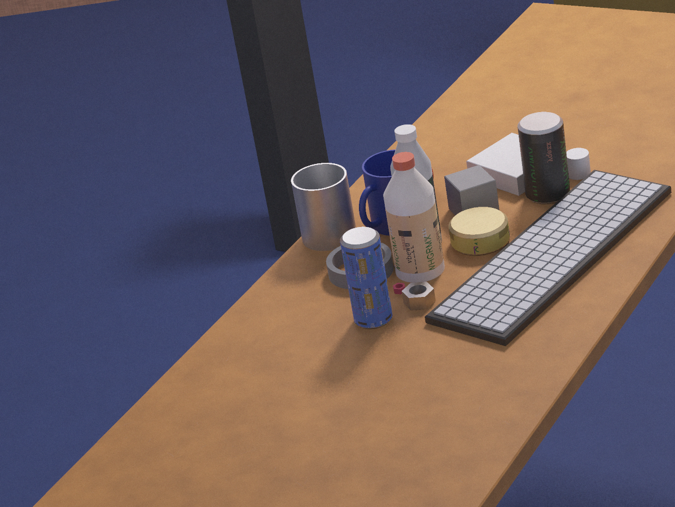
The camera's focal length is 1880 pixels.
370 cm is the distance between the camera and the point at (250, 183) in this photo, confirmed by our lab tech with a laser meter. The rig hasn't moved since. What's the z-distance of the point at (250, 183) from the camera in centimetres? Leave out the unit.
370

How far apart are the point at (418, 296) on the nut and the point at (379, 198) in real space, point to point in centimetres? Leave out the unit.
17

